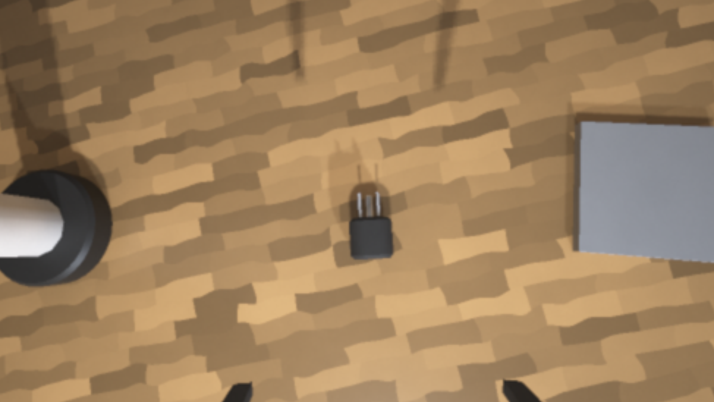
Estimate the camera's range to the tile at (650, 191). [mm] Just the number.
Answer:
238
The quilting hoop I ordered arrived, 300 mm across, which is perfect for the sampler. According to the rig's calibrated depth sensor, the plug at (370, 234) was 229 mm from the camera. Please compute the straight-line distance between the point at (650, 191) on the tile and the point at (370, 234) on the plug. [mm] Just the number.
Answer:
192
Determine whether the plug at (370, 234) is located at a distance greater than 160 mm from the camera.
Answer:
Yes.
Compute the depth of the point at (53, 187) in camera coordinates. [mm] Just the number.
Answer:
255
